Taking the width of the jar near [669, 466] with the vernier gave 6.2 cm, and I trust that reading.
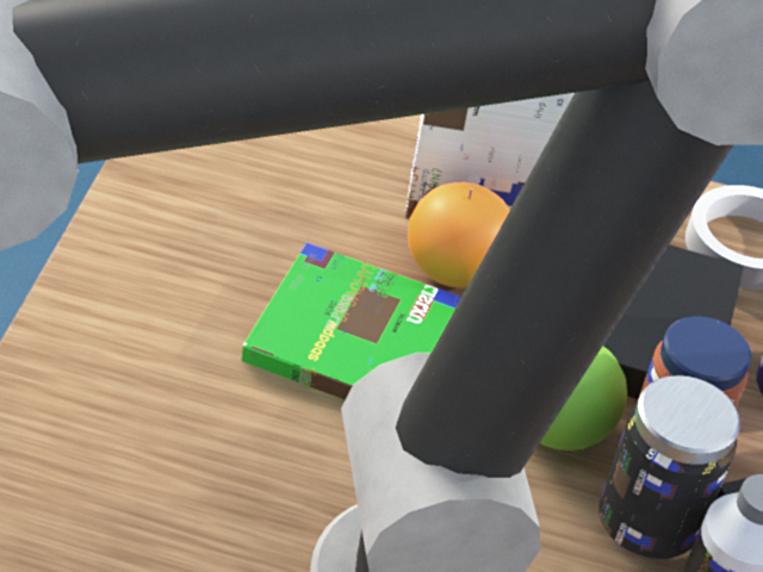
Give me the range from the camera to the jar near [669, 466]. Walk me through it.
Physical size = 6.2 cm (given)
Edges: (618, 449), (721, 485)
Size in pixels = √((721 - 618)² + (485 - 449)²) = 109 px
Focal length ≈ 1710 px
Depth = focal length · physical size / size in pixels = 1710 · 6.2 / 109 = 97.3 cm
